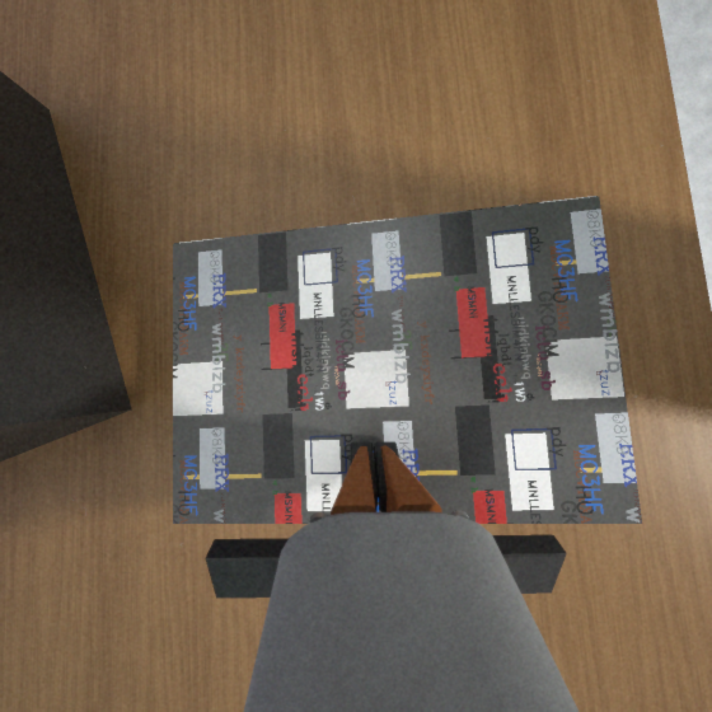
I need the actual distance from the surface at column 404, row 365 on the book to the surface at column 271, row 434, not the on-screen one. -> ~70 mm
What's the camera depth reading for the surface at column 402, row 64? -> 160 mm or so.
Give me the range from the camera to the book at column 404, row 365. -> Close to 128 mm.
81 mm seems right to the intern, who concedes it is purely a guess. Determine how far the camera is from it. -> Close to 128 mm.
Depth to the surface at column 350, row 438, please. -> 128 mm, roughly.
